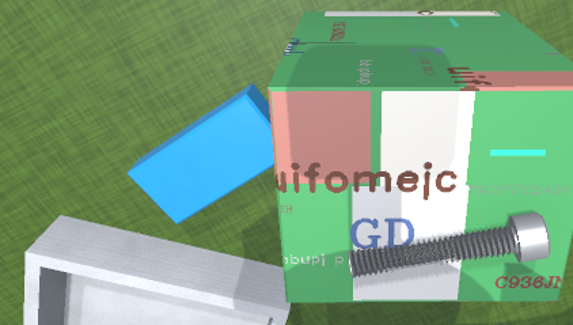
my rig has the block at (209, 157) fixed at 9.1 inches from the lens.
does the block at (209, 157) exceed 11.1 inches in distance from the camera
no

